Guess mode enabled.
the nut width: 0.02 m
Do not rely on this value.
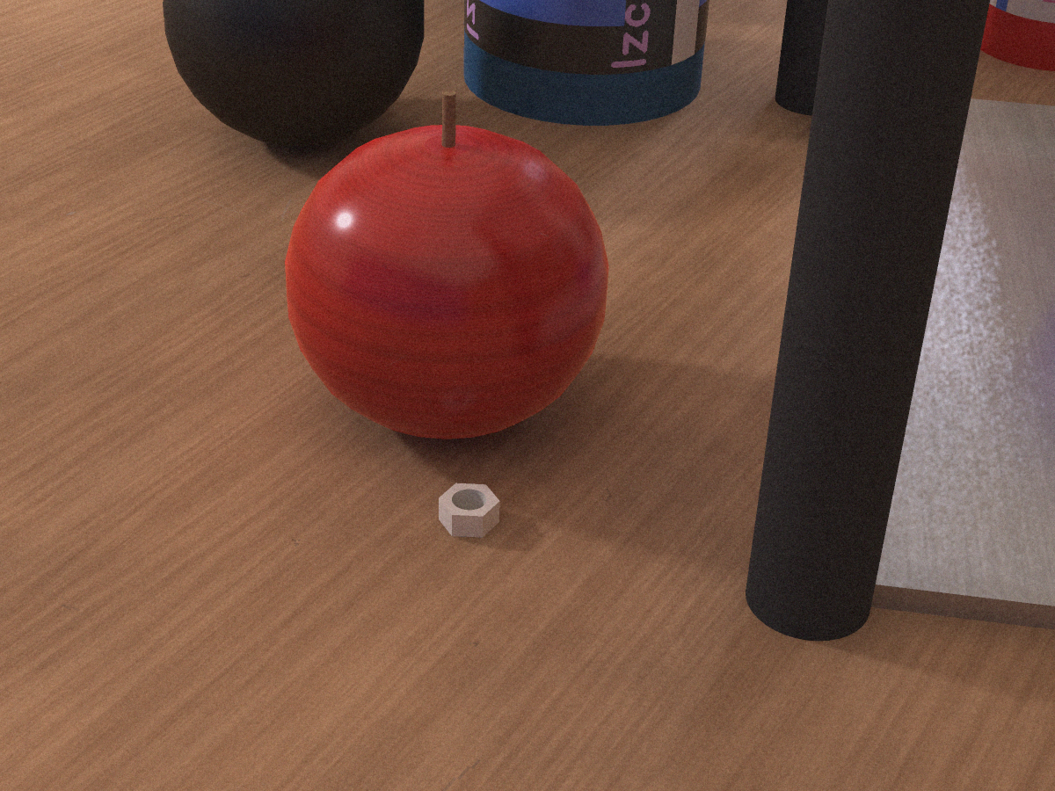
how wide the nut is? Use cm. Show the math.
Distance ≈ 29.2 cm
Edges: (439, 510), (498, 510)
Size in the image = 498 − 439 = 59 px
Focal length ≈ 1620 px
Physical size = distance × size in the image ÷ focal length = 29.2 × 59 ÷ 1620 = 1.1 cm
